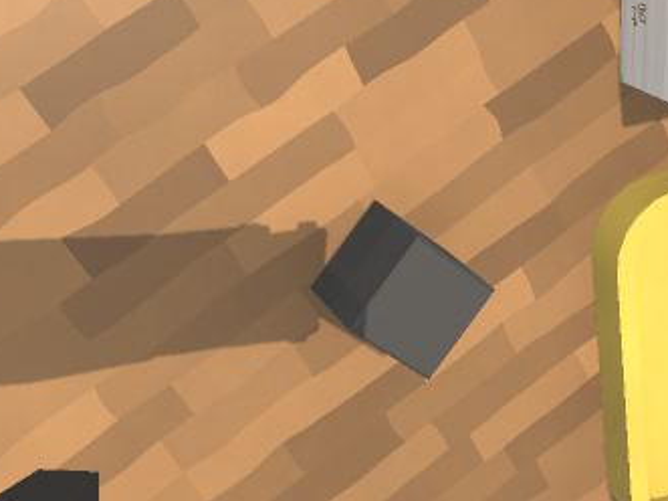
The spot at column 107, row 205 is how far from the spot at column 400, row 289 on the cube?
Approx. 7.2 centimetres.
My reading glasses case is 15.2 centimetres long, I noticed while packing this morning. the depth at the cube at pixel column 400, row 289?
Approx. 30.4 centimetres.
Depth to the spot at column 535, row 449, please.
Approx. 37.7 centimetres.
